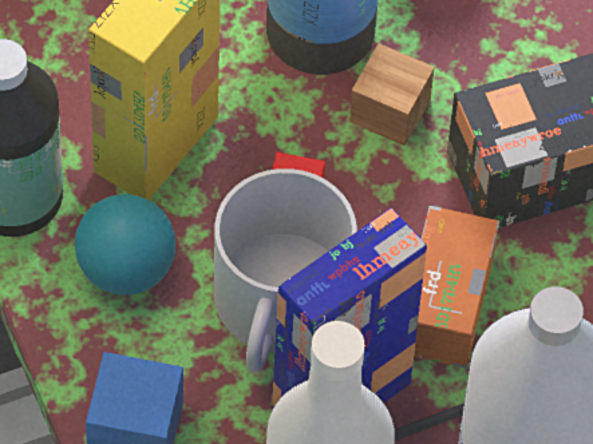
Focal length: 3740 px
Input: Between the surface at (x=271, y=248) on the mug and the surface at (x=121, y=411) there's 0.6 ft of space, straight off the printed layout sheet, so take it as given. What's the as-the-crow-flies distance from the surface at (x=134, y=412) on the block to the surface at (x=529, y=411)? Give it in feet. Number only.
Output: 1
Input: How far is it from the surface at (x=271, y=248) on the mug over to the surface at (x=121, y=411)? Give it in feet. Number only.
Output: 0.6
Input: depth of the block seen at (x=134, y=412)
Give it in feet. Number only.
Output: 7.8
